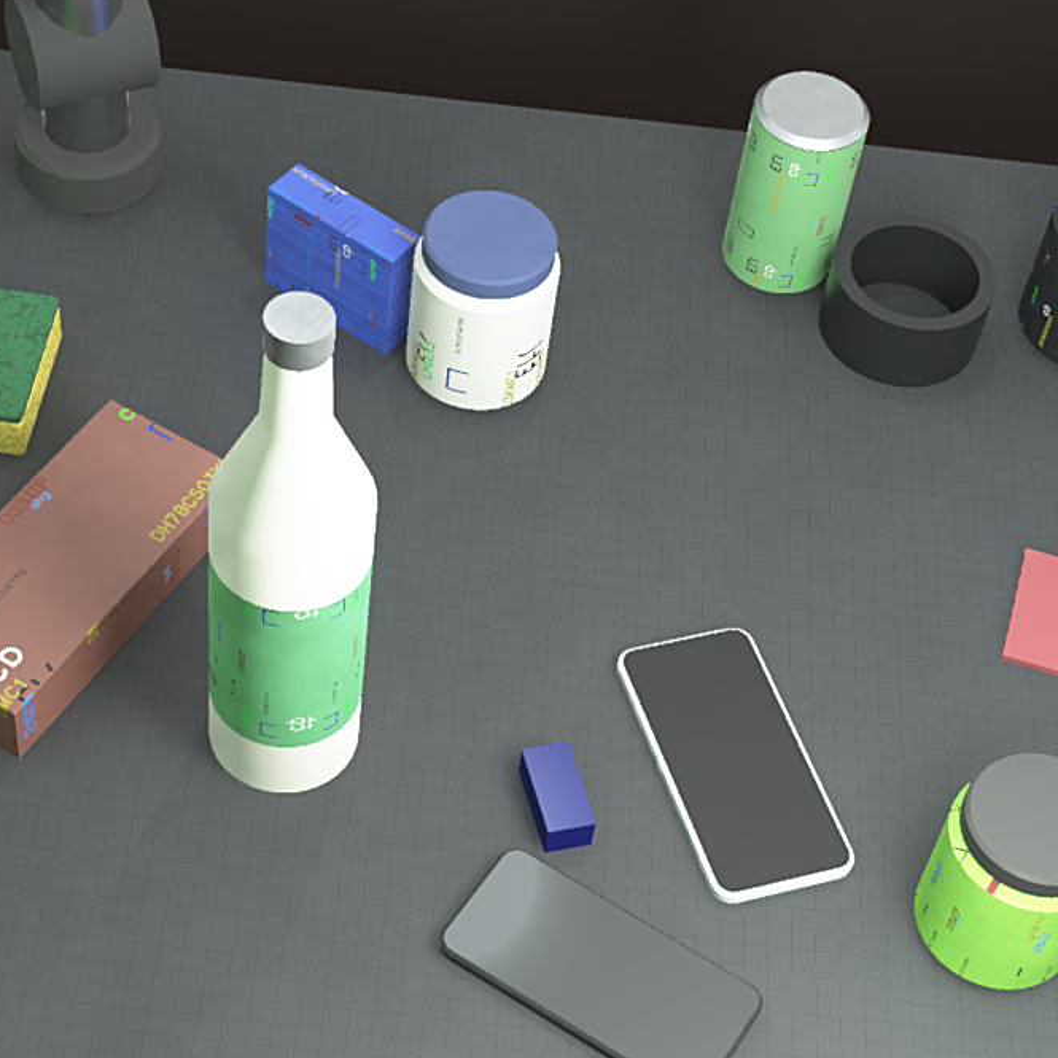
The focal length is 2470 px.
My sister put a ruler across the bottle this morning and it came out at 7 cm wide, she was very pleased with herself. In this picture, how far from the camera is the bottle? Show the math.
Physical span = 7.0 cm (given)
Edge pixels: (209, 541), (373, 541)
Apparent span = 373 - 209 = 164 px
Depth = focal length * physical span / apparent span = 2470 * 7.0 / 164 = 105.4 cm
